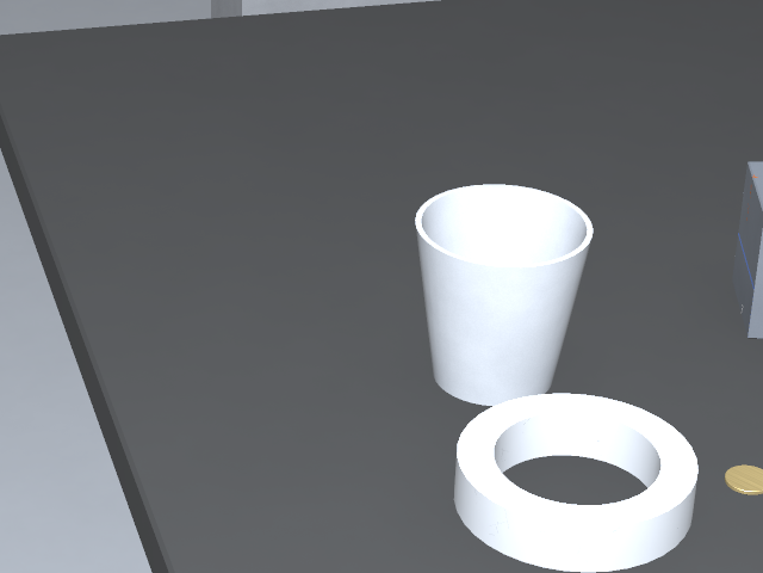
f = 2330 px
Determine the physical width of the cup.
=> Roughly 7.5 centimeters.
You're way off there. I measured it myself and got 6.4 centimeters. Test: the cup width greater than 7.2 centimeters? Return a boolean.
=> false
